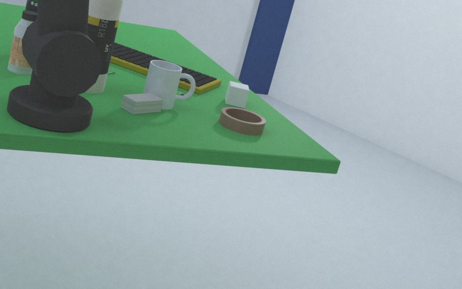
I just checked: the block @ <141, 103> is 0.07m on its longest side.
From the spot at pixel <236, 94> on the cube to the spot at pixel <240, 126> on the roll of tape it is 0.15m.
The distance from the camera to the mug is 1.35m.
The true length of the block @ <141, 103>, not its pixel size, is 0.07m.
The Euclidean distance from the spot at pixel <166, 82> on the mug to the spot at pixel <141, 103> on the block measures 0.07m.
